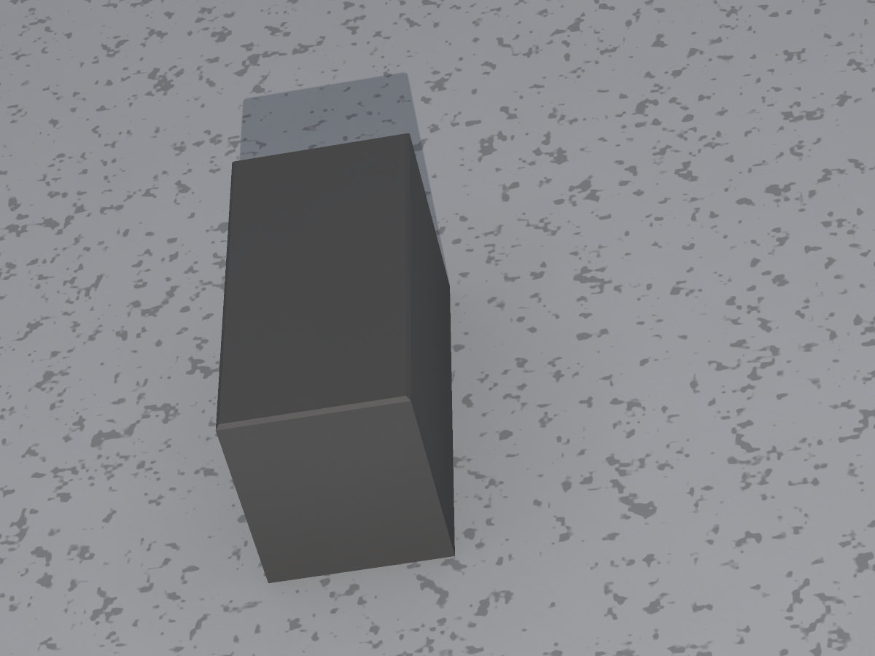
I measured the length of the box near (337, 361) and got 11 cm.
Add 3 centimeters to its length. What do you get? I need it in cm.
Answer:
14
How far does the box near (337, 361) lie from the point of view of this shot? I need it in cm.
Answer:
73
